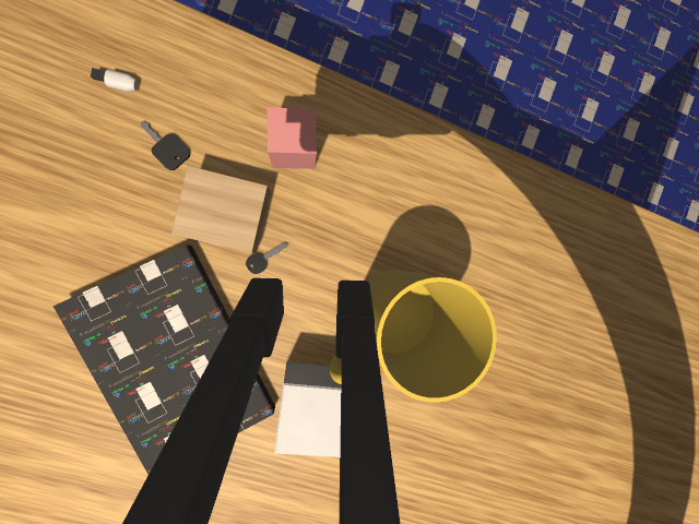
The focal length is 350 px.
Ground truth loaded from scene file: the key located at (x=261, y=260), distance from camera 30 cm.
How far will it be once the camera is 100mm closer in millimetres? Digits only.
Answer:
200
